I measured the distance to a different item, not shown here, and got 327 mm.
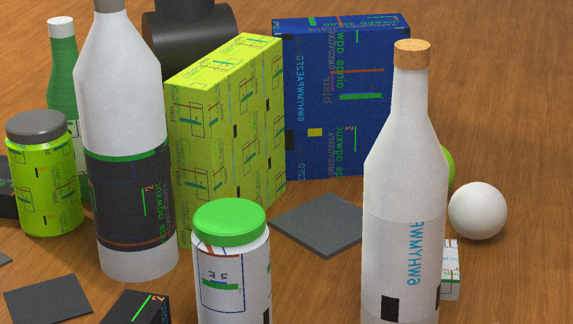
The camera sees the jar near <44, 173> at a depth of 985 mm.
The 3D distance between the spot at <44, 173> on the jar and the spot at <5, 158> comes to 181 mm.
